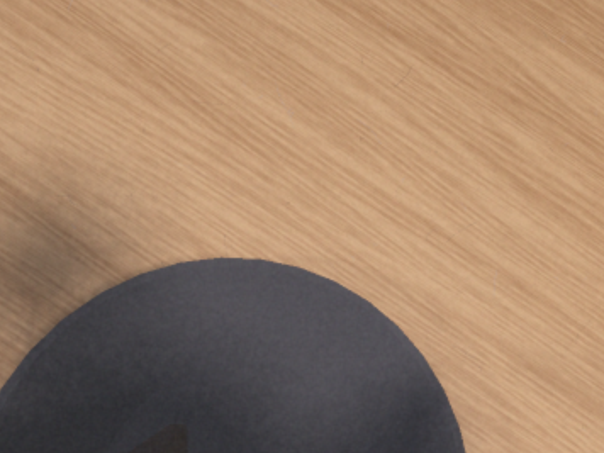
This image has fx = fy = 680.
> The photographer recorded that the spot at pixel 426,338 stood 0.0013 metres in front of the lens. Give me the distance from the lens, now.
It looks closer to 0.256 metres, so I'd double-check that 0.0013 metres.
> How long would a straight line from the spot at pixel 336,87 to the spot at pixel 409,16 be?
0.054 metres.
